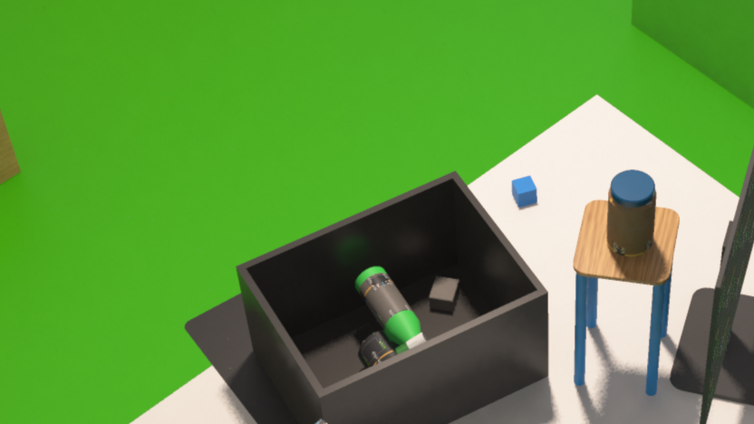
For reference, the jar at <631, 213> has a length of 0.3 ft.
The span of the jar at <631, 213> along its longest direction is 0.3 ft.
